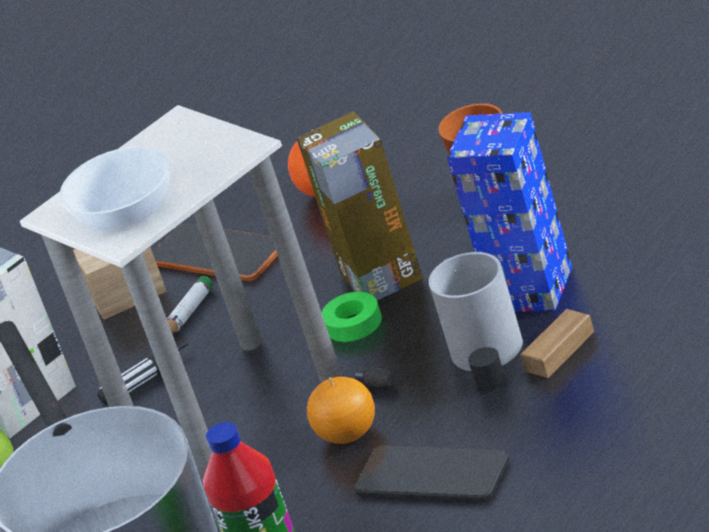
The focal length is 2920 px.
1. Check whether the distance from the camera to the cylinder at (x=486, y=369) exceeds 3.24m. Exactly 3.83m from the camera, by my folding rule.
Yes.
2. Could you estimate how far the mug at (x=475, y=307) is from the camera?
It's 3.83m away.
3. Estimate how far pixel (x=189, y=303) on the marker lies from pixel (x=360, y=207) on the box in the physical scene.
0.32m
